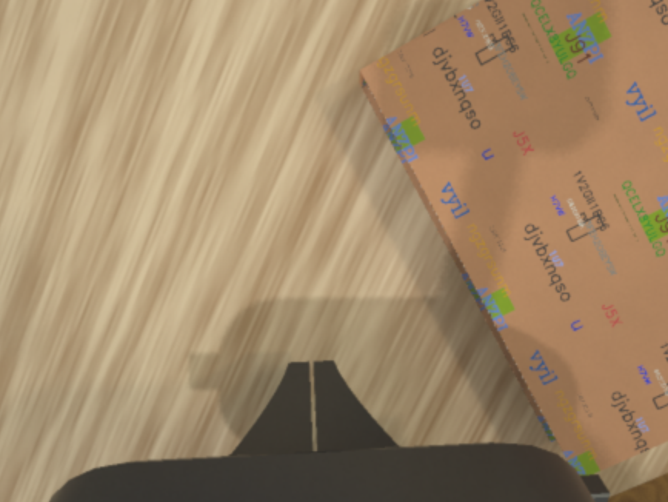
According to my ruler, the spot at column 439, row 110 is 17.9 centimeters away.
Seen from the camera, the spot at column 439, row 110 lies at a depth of 17.9 centimeters.
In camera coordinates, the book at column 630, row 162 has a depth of 17.9 centimeters.
